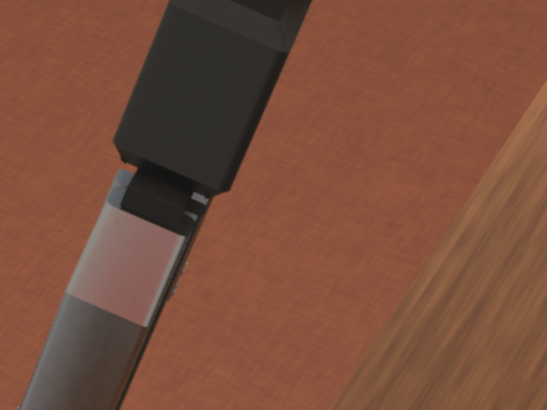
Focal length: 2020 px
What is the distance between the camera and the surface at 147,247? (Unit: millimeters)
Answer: 453
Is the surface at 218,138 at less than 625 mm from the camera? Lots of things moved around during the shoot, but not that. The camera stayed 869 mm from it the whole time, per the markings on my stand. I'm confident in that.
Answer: No
